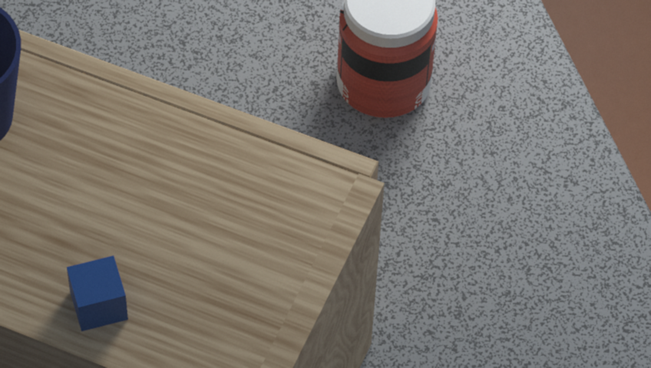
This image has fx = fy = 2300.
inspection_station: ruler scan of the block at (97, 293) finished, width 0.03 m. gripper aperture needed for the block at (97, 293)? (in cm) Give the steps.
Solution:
True size ≈ 3.0 cm (given)
No estimate is needed, so the answer is 3.0 cm.
